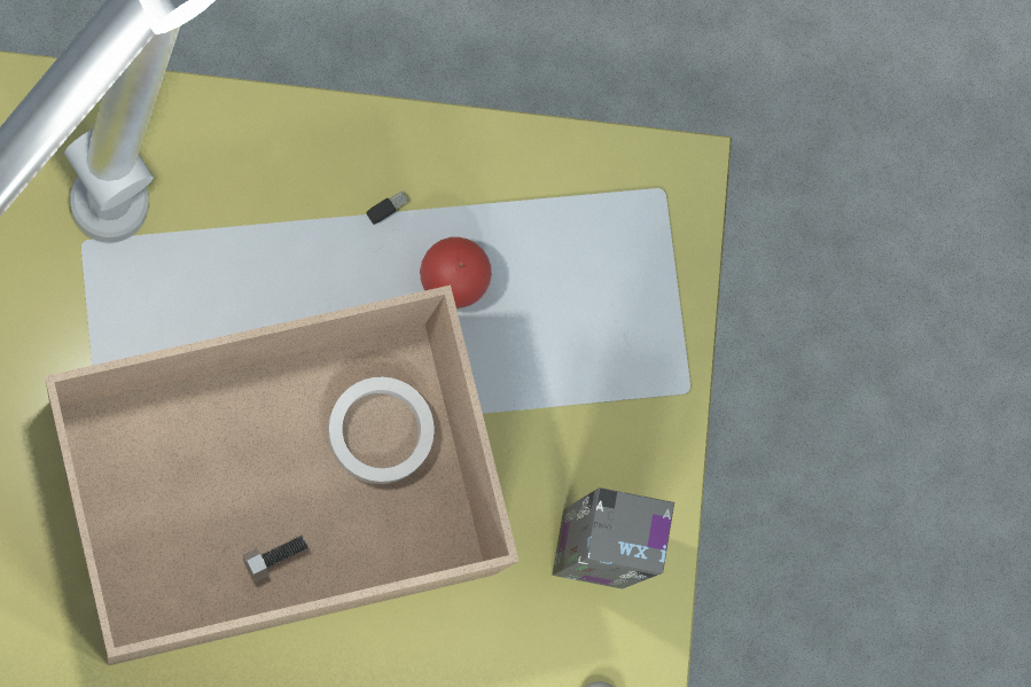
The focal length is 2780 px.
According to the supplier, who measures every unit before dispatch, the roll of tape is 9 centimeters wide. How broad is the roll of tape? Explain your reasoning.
Actual size ≈ 9.0 cm (given)
Answer: 9.0 cm
